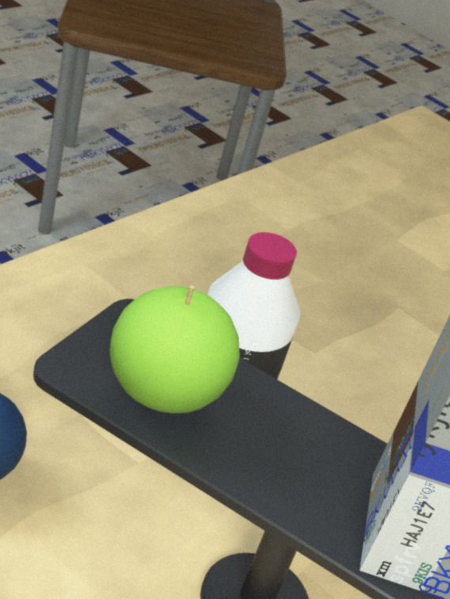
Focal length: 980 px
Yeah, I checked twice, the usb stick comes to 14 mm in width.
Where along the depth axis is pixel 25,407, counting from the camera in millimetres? 632
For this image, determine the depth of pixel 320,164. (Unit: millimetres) 985
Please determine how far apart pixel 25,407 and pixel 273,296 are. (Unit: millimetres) 179
